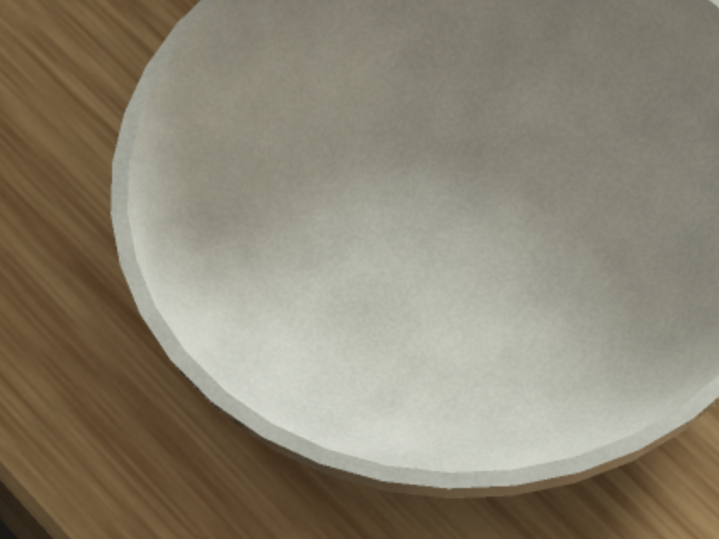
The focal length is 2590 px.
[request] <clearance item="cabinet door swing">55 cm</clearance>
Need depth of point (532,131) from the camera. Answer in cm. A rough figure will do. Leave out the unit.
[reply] 51
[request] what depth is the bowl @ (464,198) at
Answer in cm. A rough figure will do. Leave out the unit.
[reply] 50
